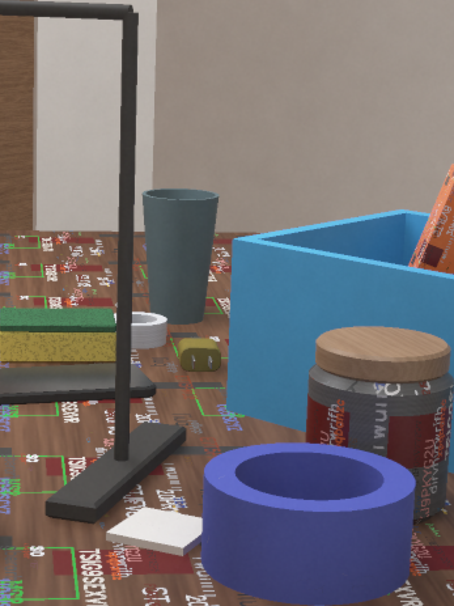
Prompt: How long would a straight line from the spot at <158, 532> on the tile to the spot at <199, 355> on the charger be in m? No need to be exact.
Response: Approx. 0.35 m.

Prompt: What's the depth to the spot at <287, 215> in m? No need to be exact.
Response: Approx. 4.35 m.

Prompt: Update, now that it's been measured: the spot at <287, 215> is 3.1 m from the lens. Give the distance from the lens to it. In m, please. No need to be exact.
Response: 3.1 m.

